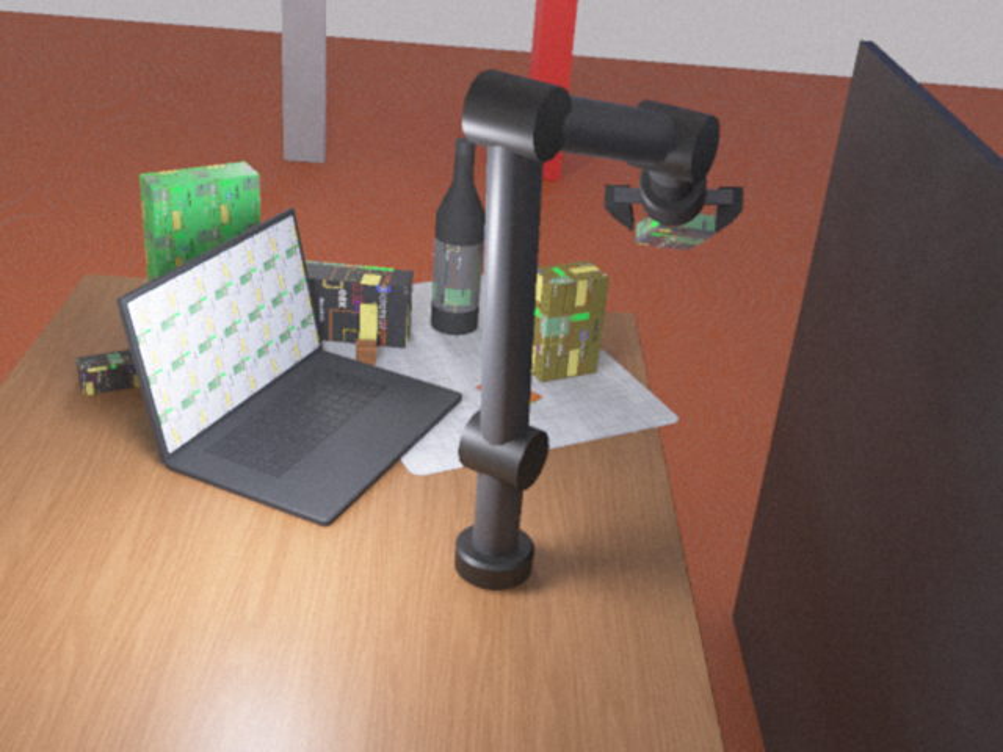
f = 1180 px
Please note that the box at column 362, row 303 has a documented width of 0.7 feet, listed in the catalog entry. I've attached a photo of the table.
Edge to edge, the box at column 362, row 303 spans 0.7 feet.
